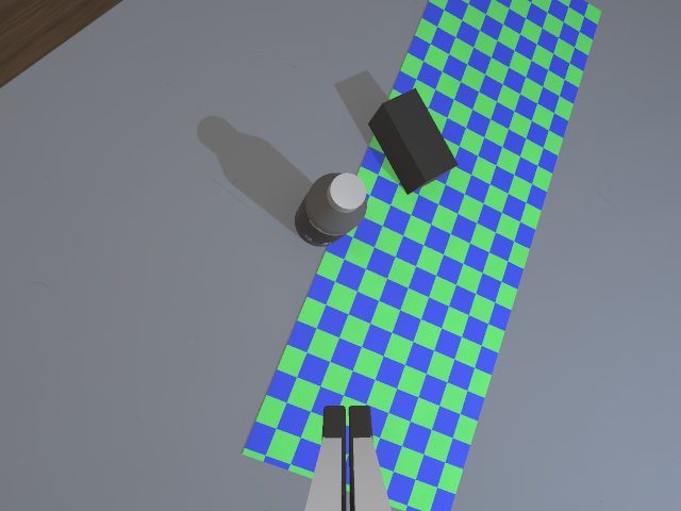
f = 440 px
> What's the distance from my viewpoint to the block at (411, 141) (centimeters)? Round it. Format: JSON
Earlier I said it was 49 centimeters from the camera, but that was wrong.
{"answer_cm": 45}
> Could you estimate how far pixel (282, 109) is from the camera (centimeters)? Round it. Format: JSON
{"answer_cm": 48}
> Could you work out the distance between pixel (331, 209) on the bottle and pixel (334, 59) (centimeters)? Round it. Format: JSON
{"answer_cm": 23}
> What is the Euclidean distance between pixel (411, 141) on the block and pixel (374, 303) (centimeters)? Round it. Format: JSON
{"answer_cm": 17}
